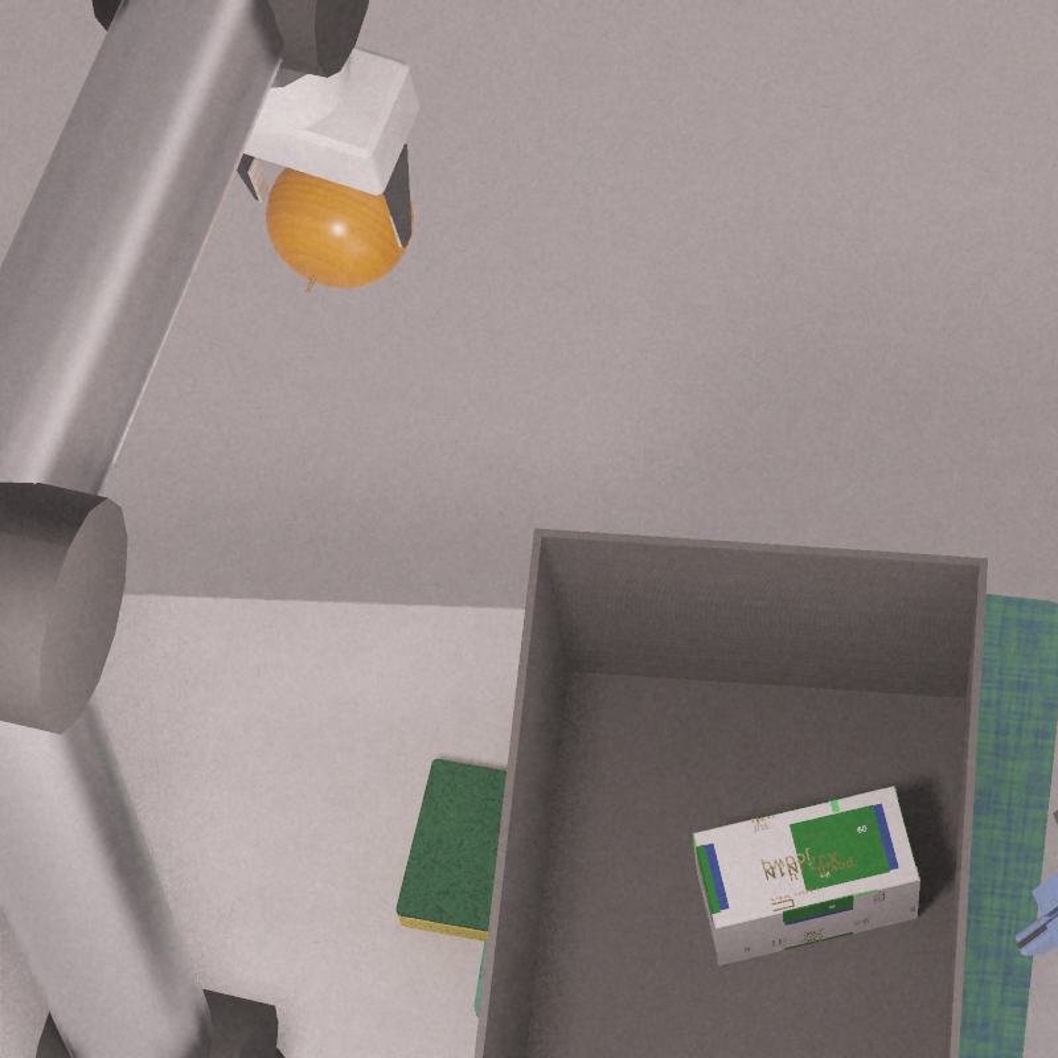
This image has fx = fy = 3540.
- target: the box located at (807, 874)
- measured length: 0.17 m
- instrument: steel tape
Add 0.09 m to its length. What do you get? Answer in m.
0.26 m
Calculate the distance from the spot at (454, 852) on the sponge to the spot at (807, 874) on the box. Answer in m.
0.3 m
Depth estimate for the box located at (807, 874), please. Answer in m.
2.81 m
